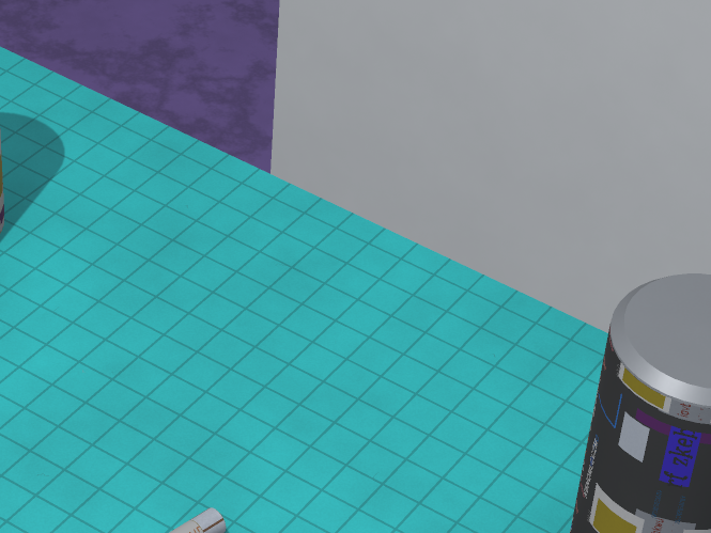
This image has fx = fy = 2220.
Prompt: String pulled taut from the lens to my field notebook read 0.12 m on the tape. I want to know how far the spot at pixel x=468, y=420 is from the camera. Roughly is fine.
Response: About 0.87 m.

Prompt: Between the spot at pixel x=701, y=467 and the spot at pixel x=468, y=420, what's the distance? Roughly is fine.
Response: About 0.16 m.

